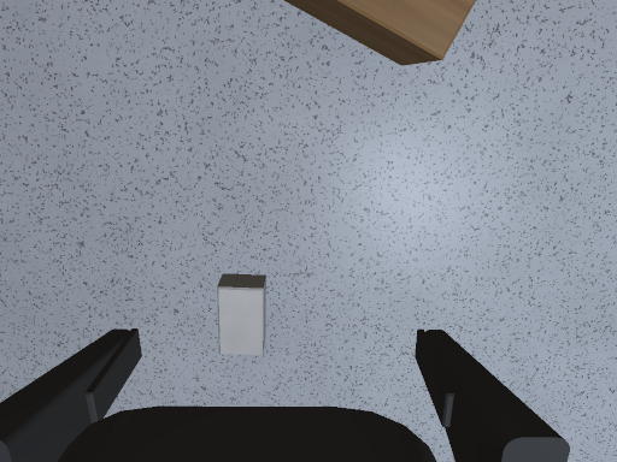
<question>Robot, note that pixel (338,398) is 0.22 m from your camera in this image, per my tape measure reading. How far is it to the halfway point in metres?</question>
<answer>0.11</answer>
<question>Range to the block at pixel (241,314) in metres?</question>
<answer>0.186</answer>
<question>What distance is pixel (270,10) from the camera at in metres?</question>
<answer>0.159</answer>
